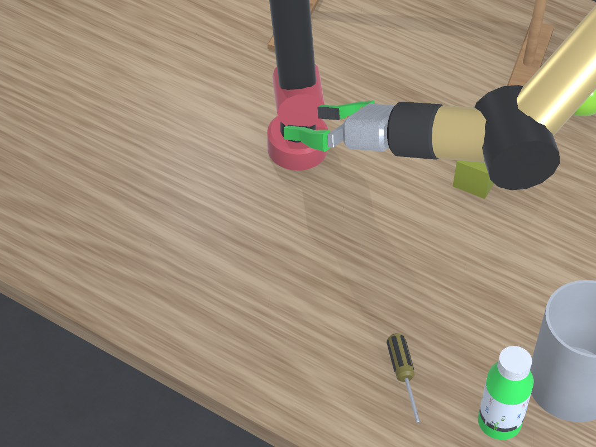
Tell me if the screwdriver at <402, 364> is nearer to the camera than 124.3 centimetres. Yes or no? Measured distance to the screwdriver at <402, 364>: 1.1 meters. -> yes
